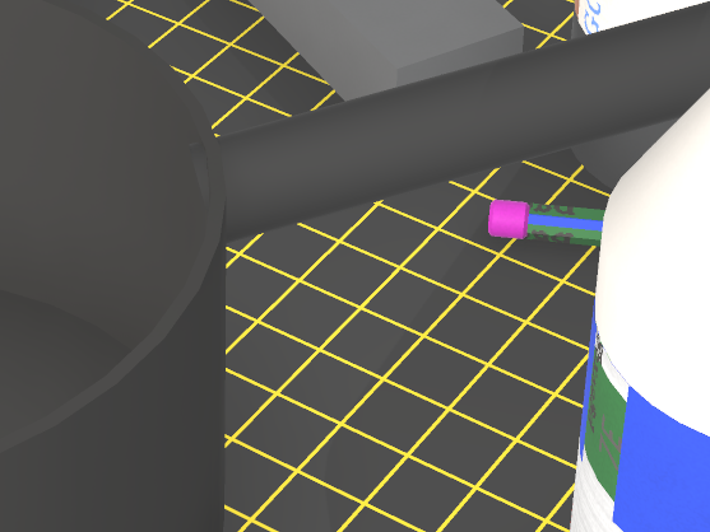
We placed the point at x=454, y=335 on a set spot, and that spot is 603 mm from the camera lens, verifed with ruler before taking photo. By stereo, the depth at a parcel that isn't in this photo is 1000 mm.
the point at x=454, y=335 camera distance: 603 mm.
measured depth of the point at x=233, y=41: 701 mm.
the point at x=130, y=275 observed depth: 574 mm.
